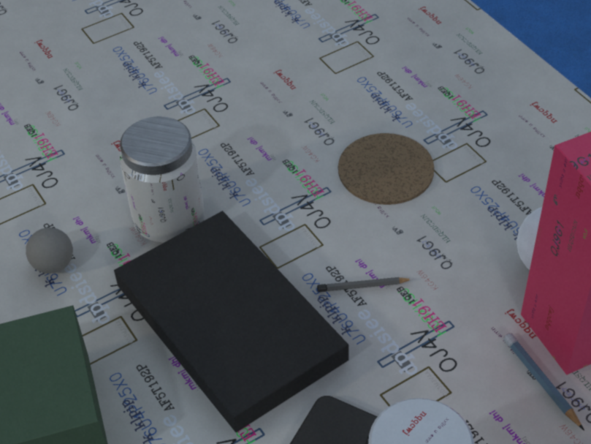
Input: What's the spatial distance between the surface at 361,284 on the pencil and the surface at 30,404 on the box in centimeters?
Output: approximately 31.8 centimeters
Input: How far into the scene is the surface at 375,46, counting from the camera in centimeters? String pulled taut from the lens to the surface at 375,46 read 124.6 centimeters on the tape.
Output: 124.6 centimeters
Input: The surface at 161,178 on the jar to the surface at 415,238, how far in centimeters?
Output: approximately 24.9 centimeters
